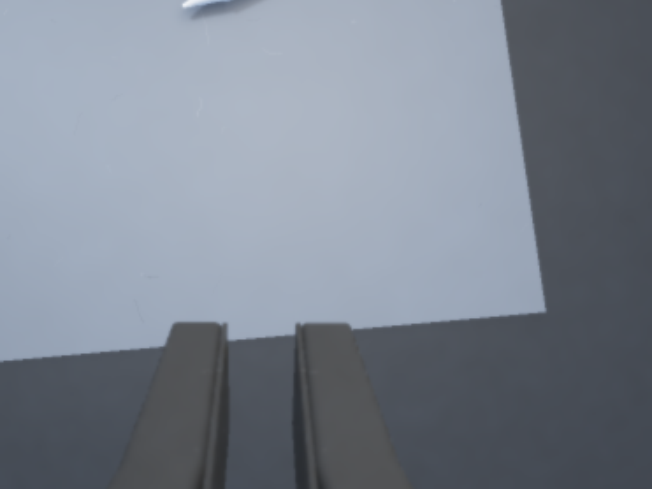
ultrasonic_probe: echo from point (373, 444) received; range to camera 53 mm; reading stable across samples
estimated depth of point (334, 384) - 60 mm
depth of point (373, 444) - 53 mm
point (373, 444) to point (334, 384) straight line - 8 mm
